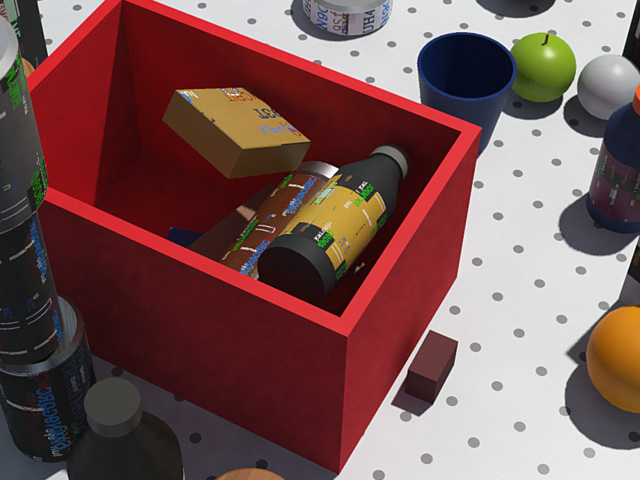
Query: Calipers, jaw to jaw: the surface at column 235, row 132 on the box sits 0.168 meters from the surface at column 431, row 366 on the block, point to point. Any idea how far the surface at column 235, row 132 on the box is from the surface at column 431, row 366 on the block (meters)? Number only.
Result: 0.168
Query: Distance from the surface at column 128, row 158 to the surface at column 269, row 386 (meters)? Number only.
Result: 0.225
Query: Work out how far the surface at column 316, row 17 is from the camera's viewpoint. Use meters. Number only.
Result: 0.895
